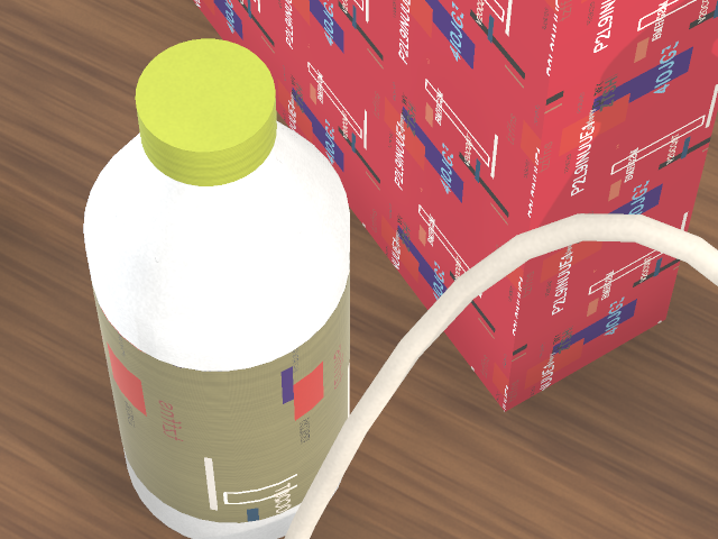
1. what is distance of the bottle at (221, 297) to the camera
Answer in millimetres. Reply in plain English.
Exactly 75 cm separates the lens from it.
That's 750 mm.
